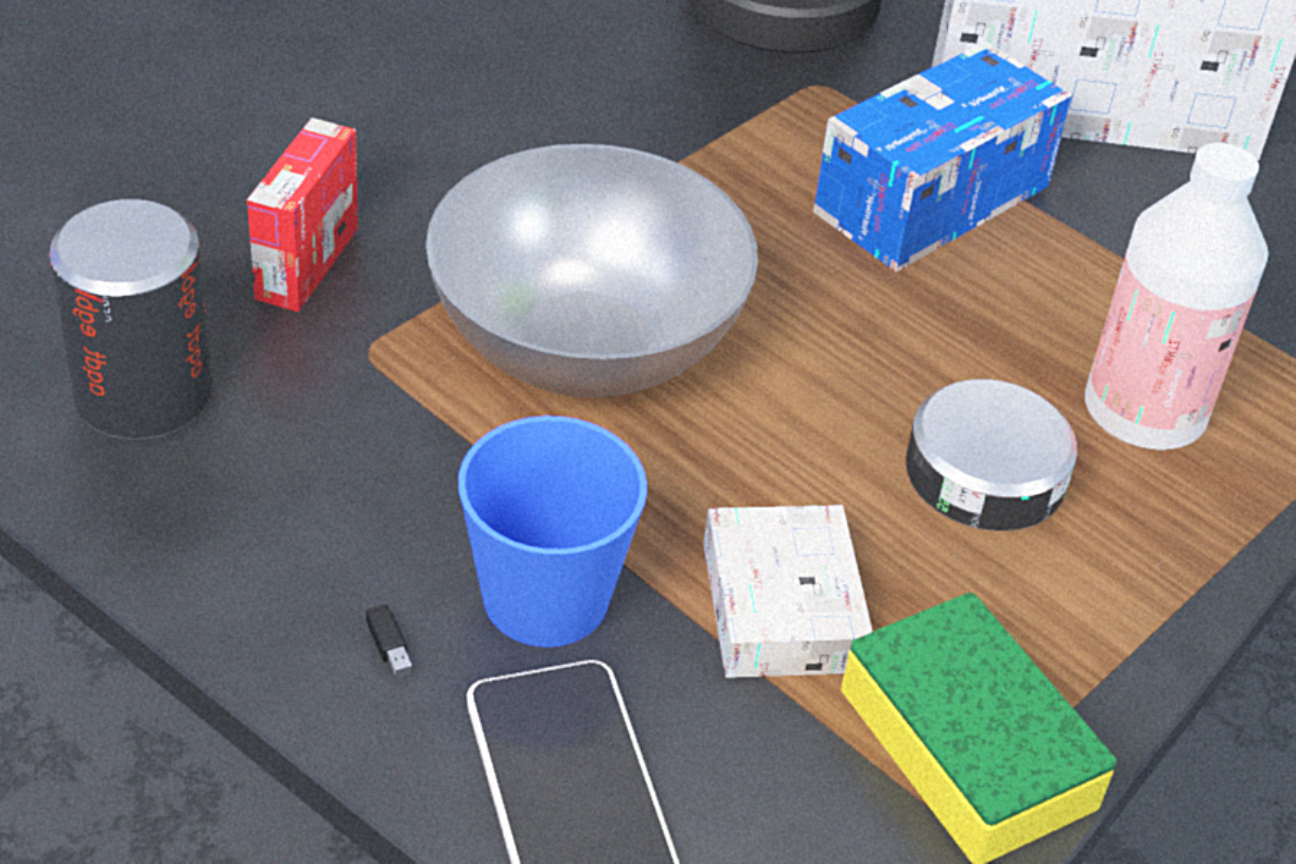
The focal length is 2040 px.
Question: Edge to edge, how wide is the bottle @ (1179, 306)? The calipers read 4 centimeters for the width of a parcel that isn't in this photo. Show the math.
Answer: Depth: about 105.5 cm
Opposite edges: (1120, 274), (1246, 315)
Apparent size = sqrt((1246 - 1120)^2 + (315 - 274)^2) = 133 px
Real size = depth * apparent size / focal length = 105.5 * 133 / 2040 = 6.9 cm
